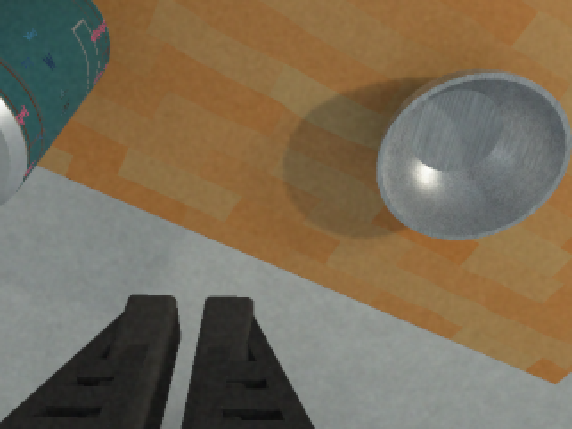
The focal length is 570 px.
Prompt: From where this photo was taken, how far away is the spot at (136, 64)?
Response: Approx. 30.3 centimeters.

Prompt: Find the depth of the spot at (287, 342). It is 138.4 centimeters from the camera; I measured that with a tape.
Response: 138.4 centimeters.

